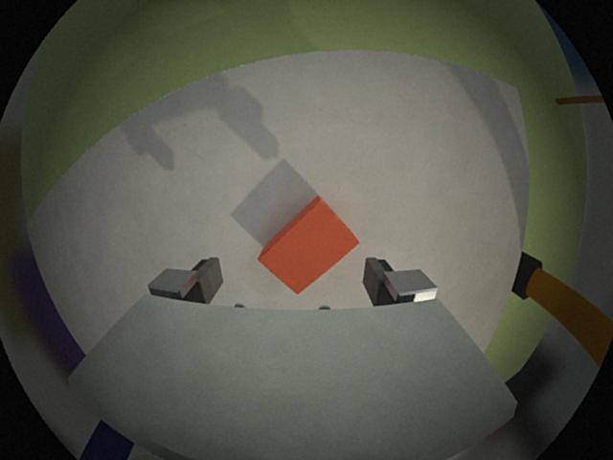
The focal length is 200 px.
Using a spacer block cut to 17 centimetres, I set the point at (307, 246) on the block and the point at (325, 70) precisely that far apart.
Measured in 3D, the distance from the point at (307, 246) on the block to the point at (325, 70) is 17 centimetres.
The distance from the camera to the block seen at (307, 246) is 17 centimetres.
